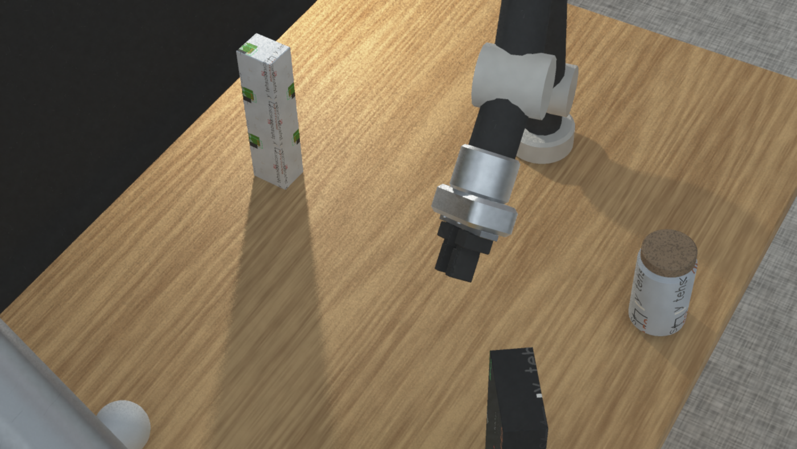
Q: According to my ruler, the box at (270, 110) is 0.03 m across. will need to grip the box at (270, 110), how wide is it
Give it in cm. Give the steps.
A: Physical span ≈ 3.0 cm (as stated)
So the width is 3.0 cm.
